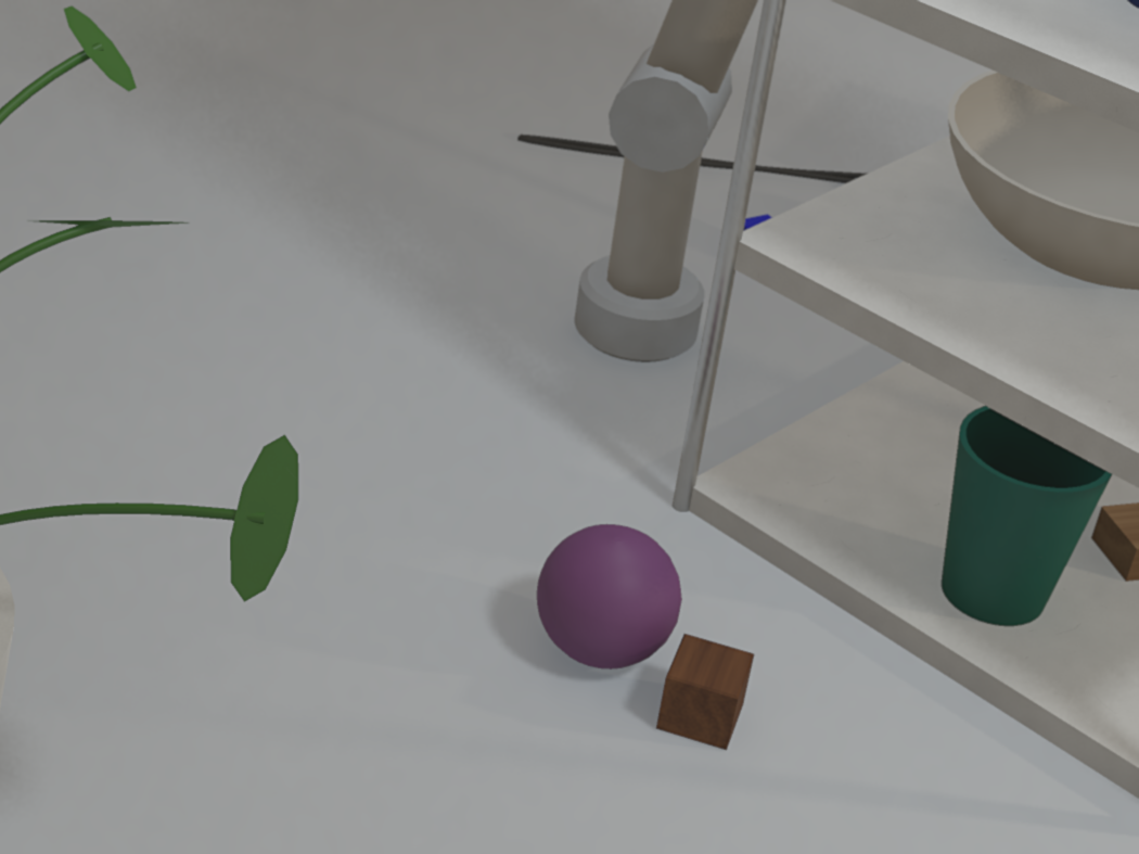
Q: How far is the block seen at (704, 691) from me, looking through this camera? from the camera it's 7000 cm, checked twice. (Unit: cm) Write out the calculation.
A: 7000 cm can't be right, so I'll go by the picture.
Physical size ≈ 3.5 cm
Endpoints: (665, 680), (743, 703)
Apparent size = √((743 - 665)² + (703 - 680)²) = 81 px
Focal length ≈ 2070 px
Depth = focal length · physical size / apparent size = 2070 · 3.5 / 81 = 89.4 cm
